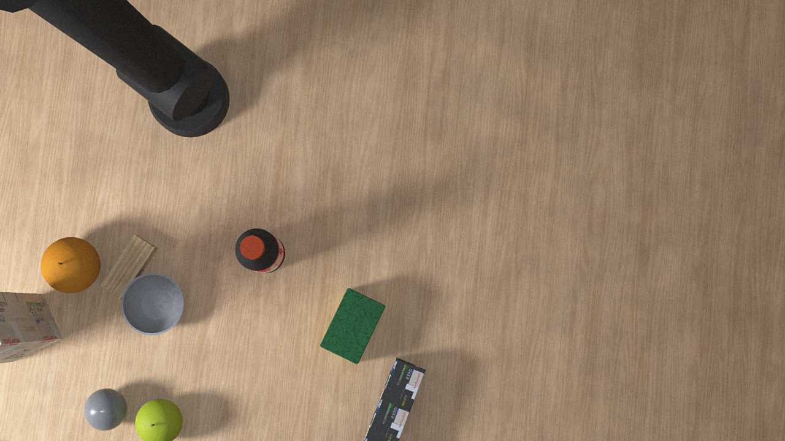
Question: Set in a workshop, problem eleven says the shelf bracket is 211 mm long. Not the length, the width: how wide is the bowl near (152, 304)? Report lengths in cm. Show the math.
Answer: Depth ≈ 124.3 cm
Edges: (130, 326), (174, 281)
Apparent size = √((174 − 130)² + (326 − 281)²) = 63 px
Focal length ≈ 900 px
Real size = depth × apparent size / focal length = 124.3 × 63 / 900 = 8.7 cm
